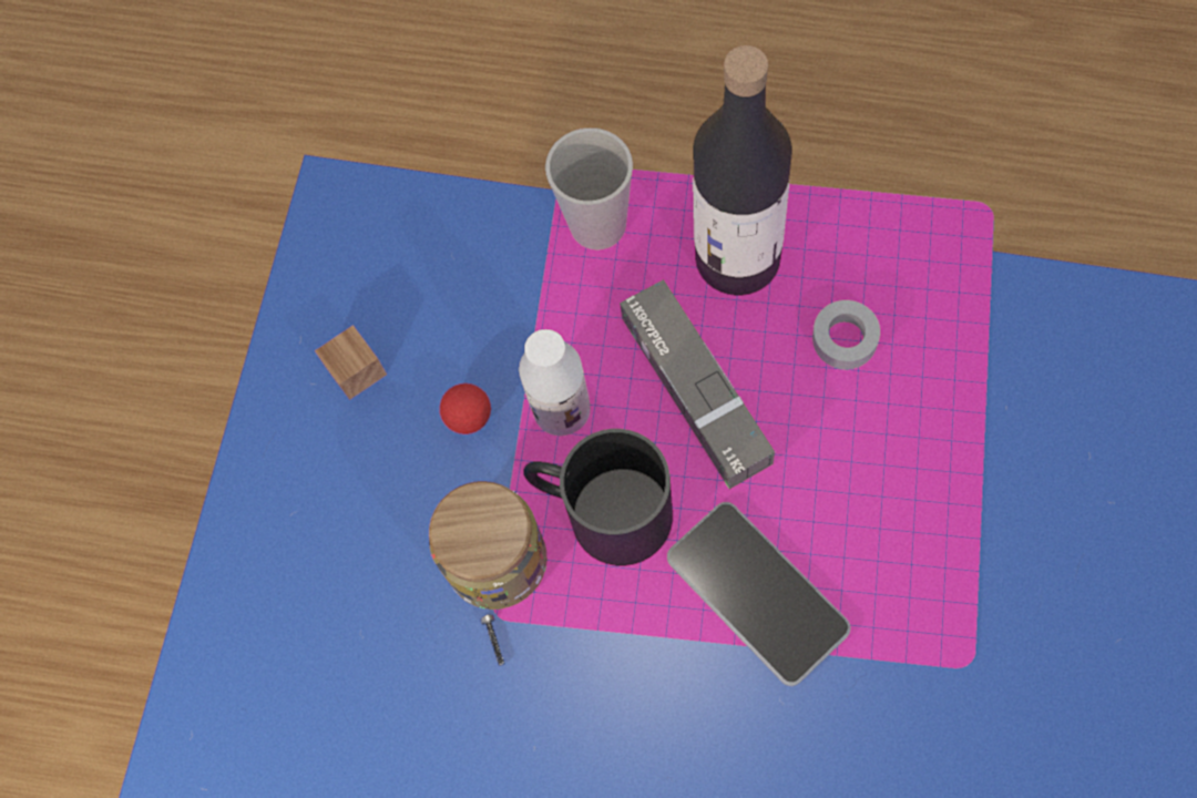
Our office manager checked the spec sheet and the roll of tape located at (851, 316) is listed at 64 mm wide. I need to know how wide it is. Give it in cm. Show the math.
Physical size ~ 6.4 cm (your figure)
There's nothing to calculate: the width is 6.4 cm.
